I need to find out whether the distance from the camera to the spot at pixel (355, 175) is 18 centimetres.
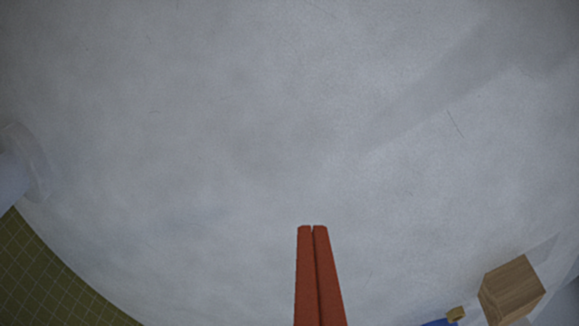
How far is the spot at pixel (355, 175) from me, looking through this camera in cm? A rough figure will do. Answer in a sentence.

The z-distance from the camera to the spot at pixel (355, 175) is 15 centimetres.

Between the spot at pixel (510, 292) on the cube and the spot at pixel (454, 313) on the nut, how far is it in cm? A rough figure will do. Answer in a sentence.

Measured point to point, the spot at pixel (454, 313) on the nut and the spot at pixel (510, 292) on the cube are 10 centimetres apart.

